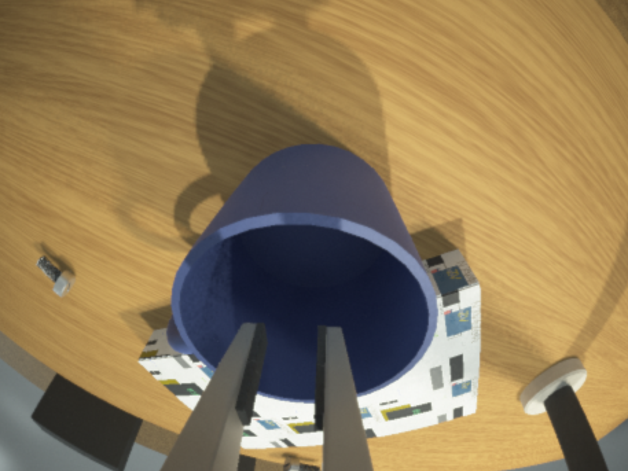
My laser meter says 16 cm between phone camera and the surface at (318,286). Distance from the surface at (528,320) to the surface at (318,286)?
16.1 cm
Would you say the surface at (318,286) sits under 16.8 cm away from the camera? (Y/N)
Y
